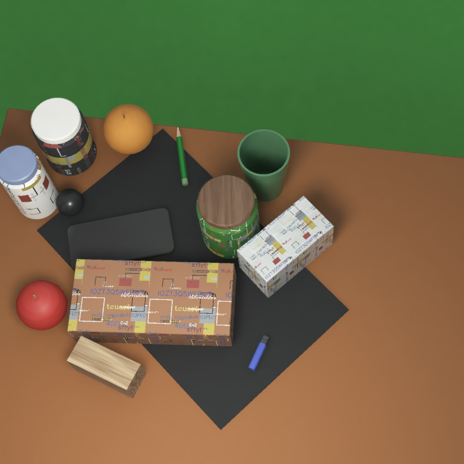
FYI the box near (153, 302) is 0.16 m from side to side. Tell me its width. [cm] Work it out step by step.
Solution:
Physical span ≈ 16.0 cm (from the question)
There's nothing to calculate: the width is 16.0 cm.
